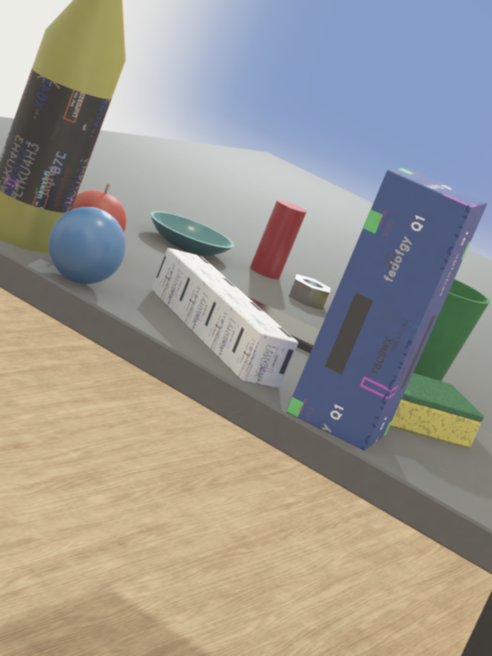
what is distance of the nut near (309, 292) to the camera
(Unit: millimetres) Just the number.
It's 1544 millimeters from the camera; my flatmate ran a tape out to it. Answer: 1544
